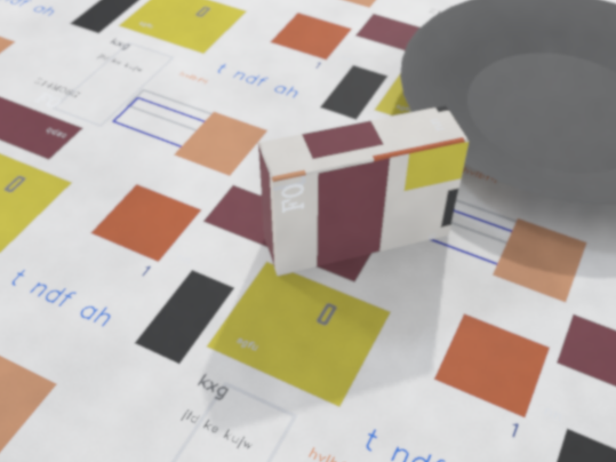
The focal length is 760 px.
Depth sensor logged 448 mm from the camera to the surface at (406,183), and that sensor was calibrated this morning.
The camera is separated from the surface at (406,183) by 448 mm.
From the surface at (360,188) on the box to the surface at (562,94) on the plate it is 240 mm.
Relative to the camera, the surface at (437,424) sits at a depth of 410 mm.
